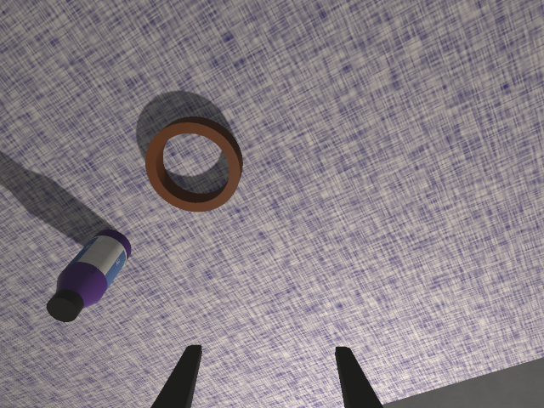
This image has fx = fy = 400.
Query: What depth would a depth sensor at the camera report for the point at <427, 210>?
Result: 442 millimeters
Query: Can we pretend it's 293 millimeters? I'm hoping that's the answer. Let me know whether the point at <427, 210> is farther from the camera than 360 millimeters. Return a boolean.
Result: True
